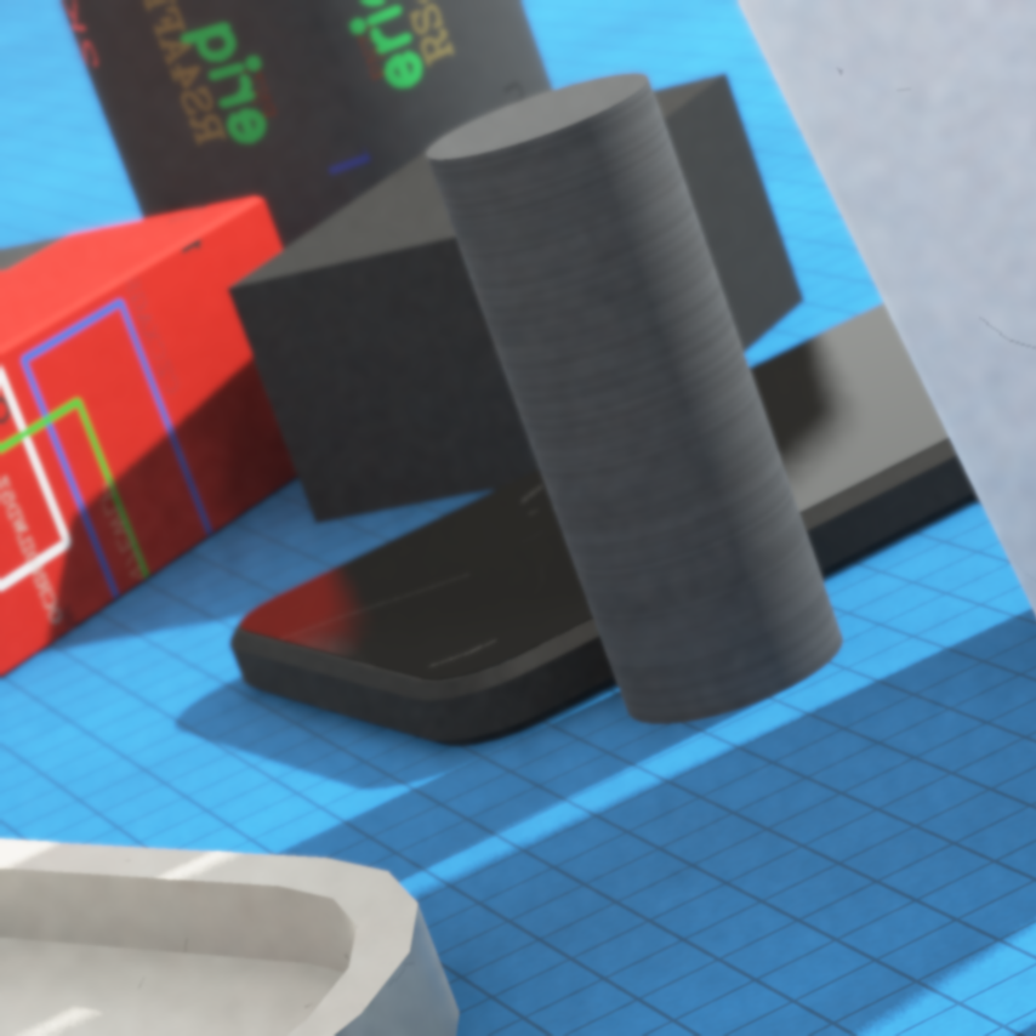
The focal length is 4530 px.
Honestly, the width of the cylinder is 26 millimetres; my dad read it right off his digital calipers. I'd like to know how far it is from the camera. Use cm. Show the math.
True span ≈ 2.6 cm, as given
Opposite edges: (530, 440), (747, 362)
Span in the image = √((747 − 530)² + (440 − 362)²) = 231 px
Distance from the camera = focal length × true span ÷ span in the image = 4530 × 2.6 ÷ 231 = 51.0 cm
